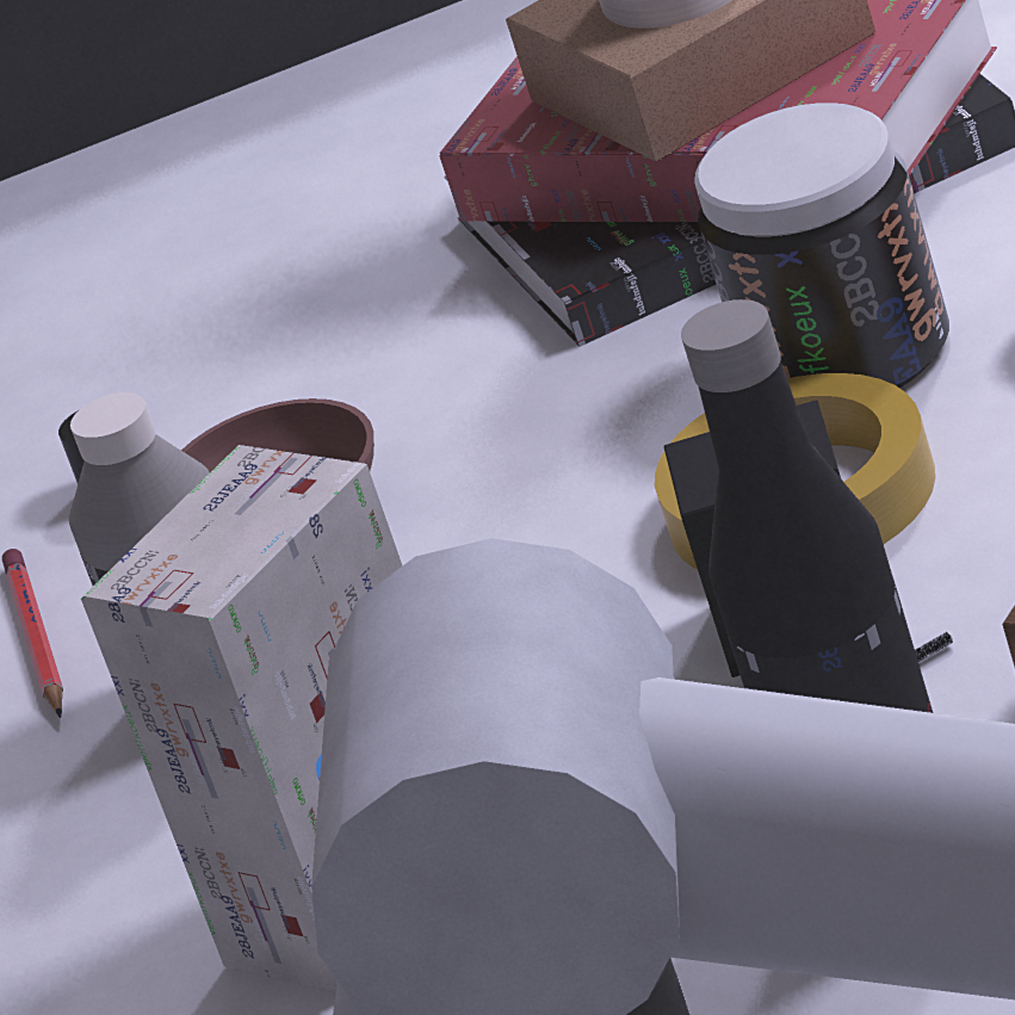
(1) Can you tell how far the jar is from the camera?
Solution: 2.16 m
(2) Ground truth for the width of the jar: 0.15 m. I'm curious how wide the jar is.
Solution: 0.15 m
